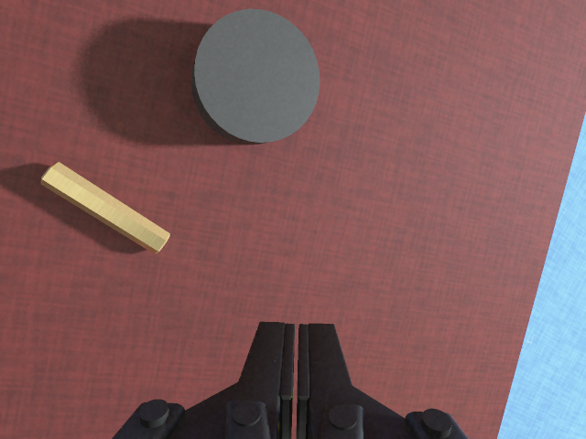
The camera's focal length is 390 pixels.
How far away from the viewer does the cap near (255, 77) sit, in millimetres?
129mm
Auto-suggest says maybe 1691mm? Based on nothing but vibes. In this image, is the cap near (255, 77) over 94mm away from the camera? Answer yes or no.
yes
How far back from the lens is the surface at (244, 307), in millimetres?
158mm
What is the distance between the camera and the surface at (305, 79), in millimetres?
134mm
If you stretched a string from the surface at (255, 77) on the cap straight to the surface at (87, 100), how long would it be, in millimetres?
57mm
